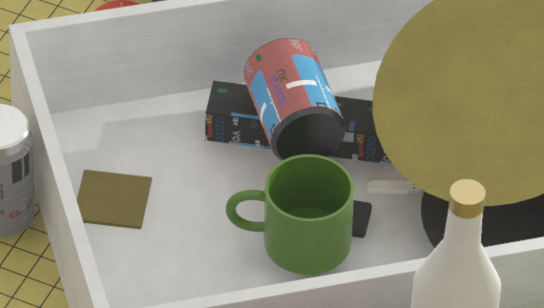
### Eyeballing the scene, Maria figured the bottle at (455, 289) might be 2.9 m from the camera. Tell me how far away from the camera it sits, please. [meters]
approximately 2.62 m

